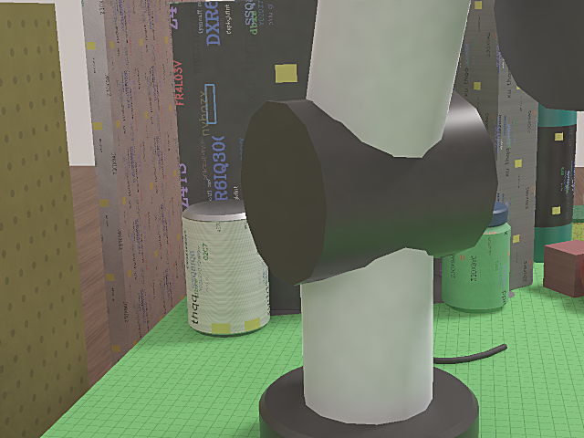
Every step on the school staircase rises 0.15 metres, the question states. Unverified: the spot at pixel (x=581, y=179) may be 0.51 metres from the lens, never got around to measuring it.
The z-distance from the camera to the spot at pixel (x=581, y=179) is 4.921 metres.
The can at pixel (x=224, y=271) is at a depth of 0.748 metres.
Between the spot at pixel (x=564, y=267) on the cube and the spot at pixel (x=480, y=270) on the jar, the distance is 0.11 metres.
